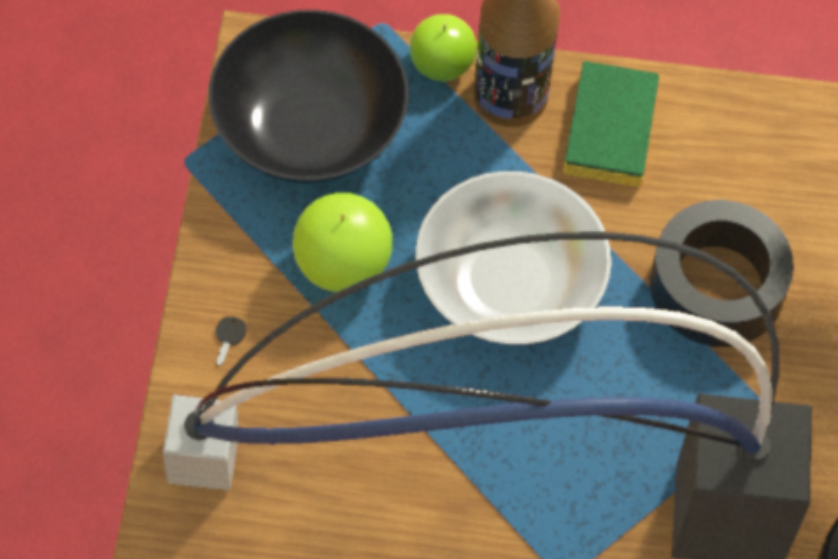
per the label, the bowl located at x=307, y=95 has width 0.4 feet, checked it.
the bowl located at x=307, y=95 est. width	0.4 feet.
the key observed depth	4.8 feet.
